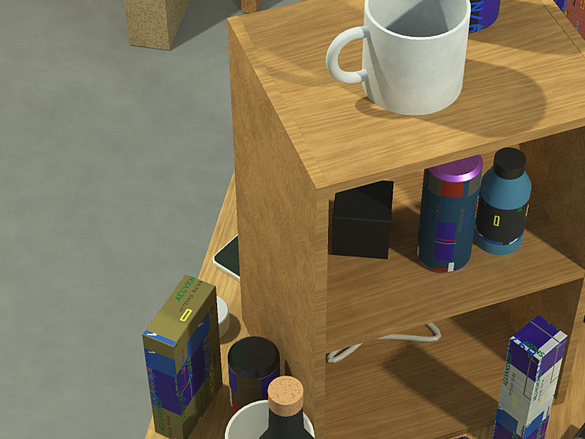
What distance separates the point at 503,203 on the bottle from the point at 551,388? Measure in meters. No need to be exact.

0.2 metres

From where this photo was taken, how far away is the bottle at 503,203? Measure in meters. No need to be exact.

1.3 metres

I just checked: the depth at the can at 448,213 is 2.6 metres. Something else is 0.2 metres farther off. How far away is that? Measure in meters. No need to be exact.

2.8 metres

